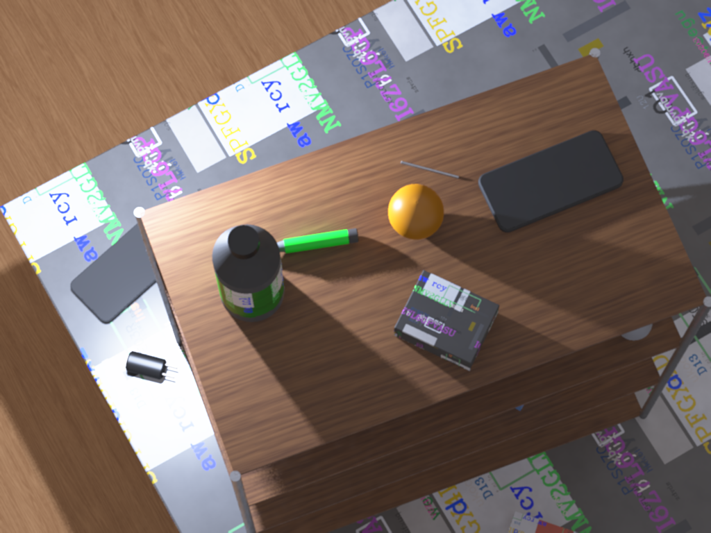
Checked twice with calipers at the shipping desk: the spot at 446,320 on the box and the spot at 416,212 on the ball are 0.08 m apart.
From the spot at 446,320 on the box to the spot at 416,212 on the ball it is 0.08 m.
